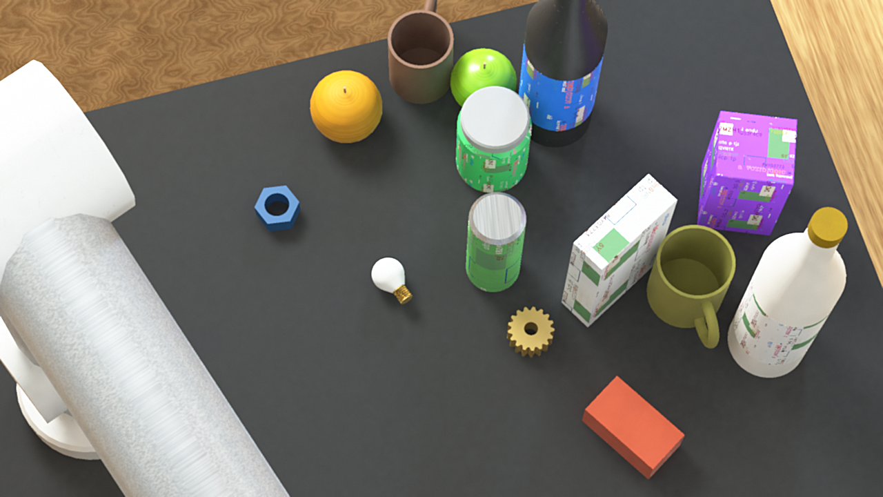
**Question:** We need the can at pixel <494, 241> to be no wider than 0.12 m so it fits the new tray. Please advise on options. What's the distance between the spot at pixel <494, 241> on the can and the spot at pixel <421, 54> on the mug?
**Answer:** 0.3 m

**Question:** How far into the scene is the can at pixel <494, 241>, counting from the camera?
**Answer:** 1.7 m

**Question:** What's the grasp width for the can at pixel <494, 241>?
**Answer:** 0.05 m

